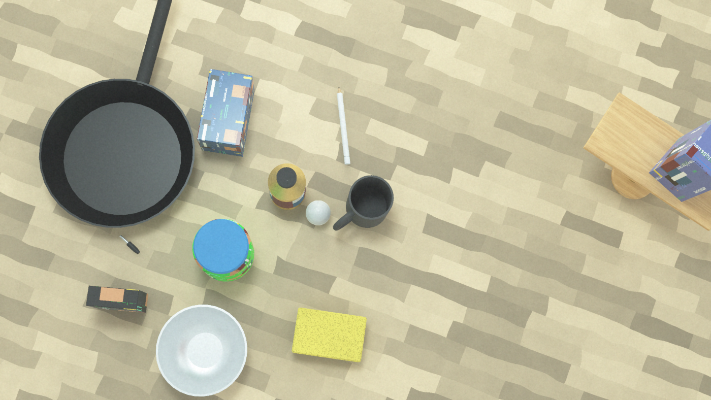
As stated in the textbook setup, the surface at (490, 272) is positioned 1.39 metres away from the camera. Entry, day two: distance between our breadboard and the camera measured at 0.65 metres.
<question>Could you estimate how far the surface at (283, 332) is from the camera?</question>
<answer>1.35 metres from the camera.</answer>
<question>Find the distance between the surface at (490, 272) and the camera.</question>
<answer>The stated value is 1.39 metres.</answer>
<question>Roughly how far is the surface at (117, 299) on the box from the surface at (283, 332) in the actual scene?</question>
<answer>Straight line: 0.26 metres.</answer>
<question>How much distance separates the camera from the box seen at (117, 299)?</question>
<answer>Depth: 1.27 metres.</answer>
